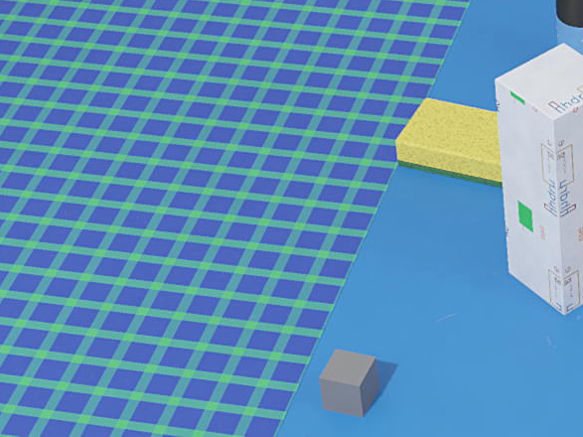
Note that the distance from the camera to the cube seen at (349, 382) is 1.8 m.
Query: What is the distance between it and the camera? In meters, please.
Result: 1.8 m, going by the figure you gave.
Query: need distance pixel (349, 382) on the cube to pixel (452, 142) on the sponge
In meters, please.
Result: I get 0.31 m.
